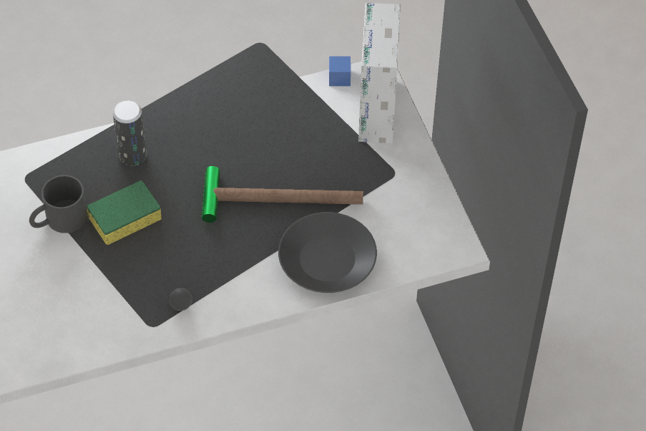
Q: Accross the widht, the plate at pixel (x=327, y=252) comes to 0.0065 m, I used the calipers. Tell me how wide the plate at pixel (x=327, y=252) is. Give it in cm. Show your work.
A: 0.0065 m can't be right, so I'll go by the picture.
Depth ≈ 302.1 cm
Endpoints: (278, 252), (376, 252)
Span in the image = 376 − 278 = 98 px
Focal length ≈ 1690 px
True span = depth × span in the image ÷ focal length = 302.1 × 98 ÷ 1690 = 17.5 cm
